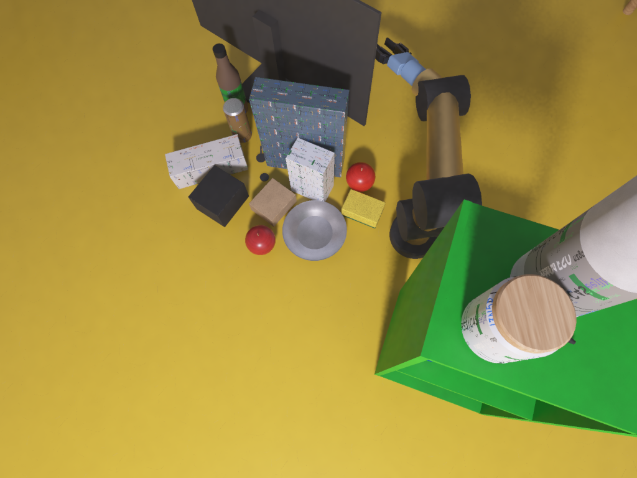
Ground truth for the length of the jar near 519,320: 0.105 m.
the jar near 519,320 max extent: 0.105 m
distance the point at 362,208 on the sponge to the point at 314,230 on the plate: 0.121 m
